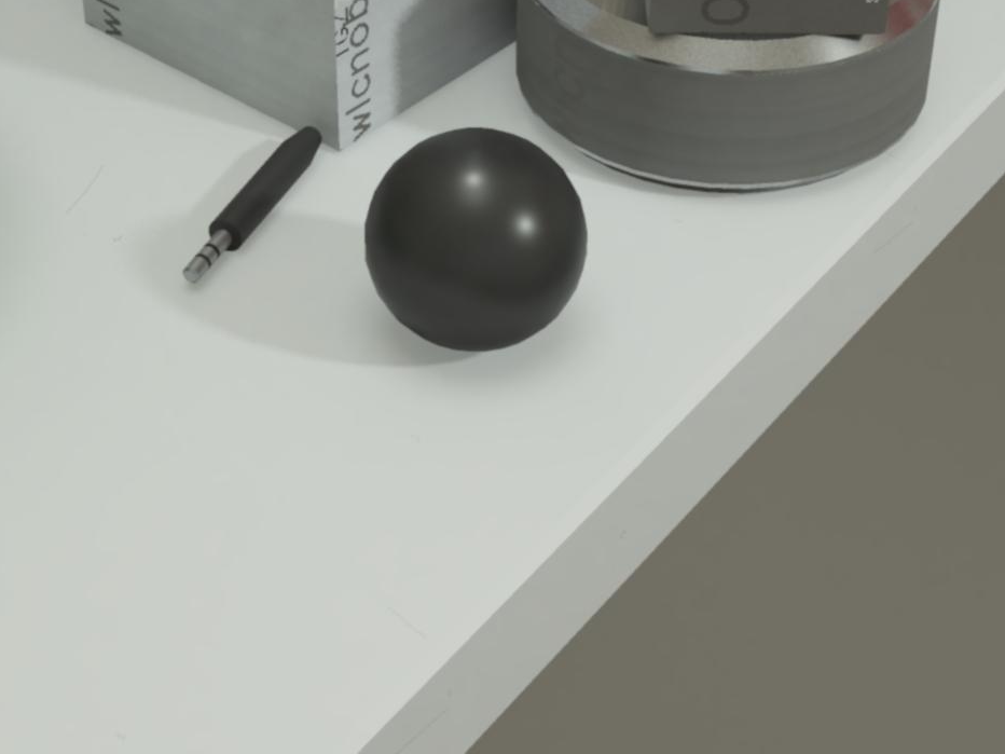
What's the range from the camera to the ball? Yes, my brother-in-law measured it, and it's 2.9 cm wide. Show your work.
True size = 2.9 cm (from the question)
Opposite edges: (365, 239), (587, 239)
Size in pixels = 587 − 365 = 222 px
Focal length ≈ 2480 px
Distance from the camera = focal length × true size ÷ size in pixels = 2480 × 2.9 ÷ 222 = 32.4 cm
